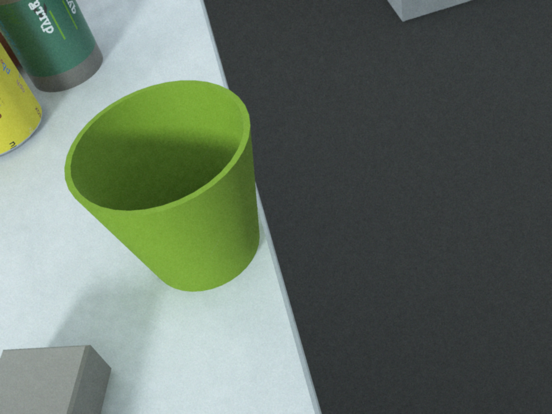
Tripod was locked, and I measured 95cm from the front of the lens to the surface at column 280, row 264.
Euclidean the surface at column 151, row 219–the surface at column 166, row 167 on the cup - 7cm.
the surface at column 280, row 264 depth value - 95cm.
